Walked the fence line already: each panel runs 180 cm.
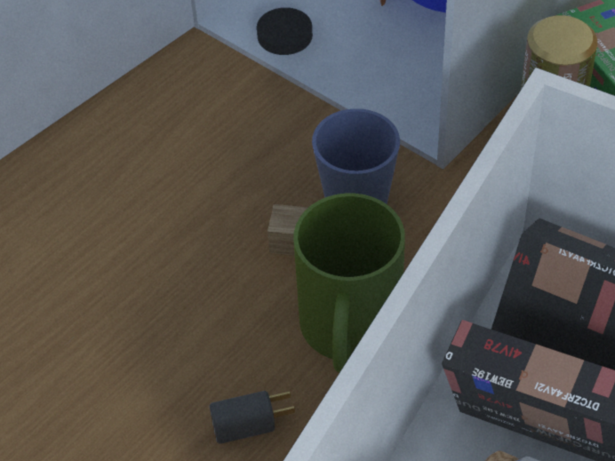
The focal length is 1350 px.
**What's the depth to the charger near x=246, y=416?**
94 cm

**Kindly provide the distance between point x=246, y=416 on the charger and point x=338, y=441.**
15 cm

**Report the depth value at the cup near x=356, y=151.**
108 cm

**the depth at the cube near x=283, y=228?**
105 cm

